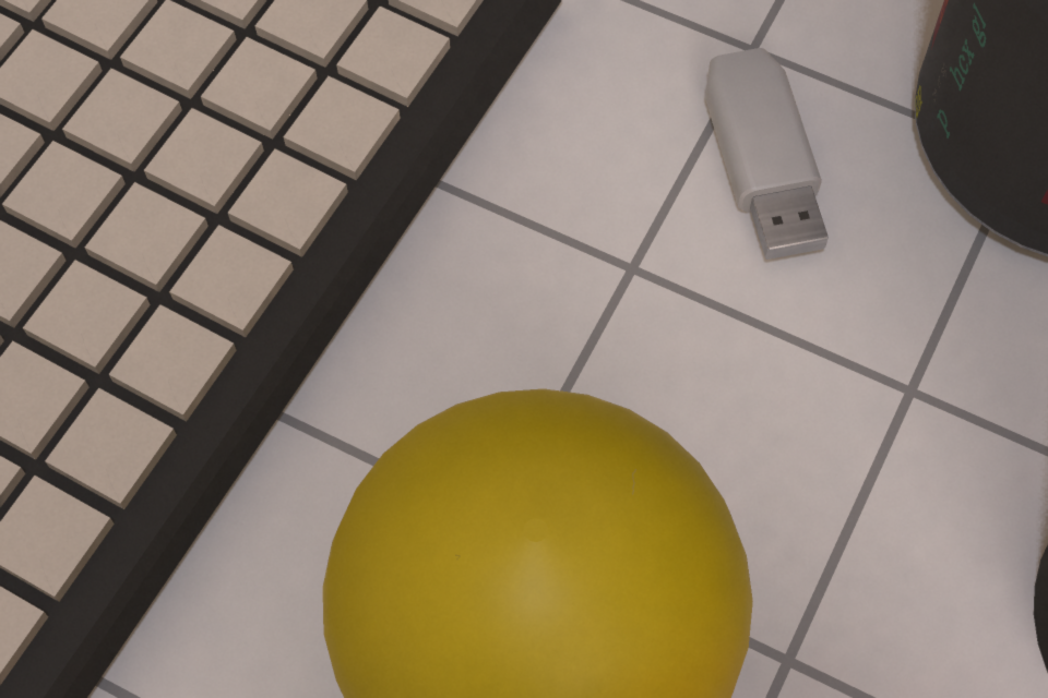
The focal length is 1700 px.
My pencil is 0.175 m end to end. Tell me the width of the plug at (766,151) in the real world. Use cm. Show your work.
Distance ~ 33.1 cm
Edge pixels: (726, 165), (808, 140)
Span in pixels = sqrt((808 - 726)**2 + (165 - 140)**2) = 86 px
Real span = distance * span in pixels / focal length = 33.1 * 86 / 1700 = 1.7 cm
